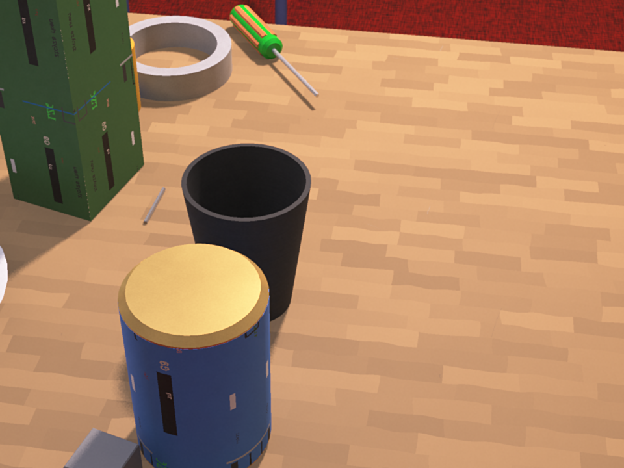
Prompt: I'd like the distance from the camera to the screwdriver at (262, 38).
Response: roughly 88 centimetres

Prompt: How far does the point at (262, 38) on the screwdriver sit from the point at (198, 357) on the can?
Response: roughly 45.5 centimetres

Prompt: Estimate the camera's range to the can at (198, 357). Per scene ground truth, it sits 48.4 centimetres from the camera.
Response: 48.4 centimetres

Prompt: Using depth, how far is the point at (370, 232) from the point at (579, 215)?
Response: roughly 15 centimetres

